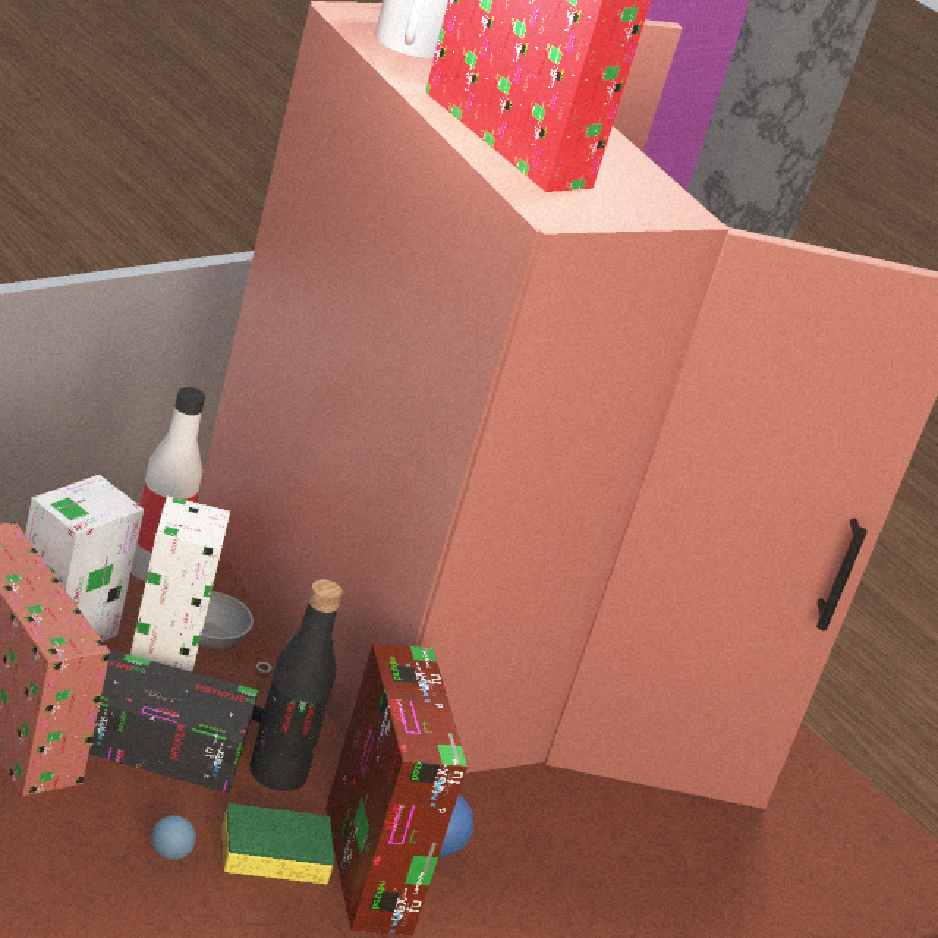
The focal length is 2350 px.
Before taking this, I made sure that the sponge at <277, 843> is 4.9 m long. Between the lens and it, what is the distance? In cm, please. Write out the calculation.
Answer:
4.9 m can't be right, so I'll go by the picture.
True span ≈ 10.8 cm
Edge pixels: (223, 837), (334, 850)
Apparent span = √((334 − 223)² + (850 − 837)²) = 112 px
Distance from the camera = focal length × true span / apparent span = 2350 × 10.8 / 112 = 226.6 cm
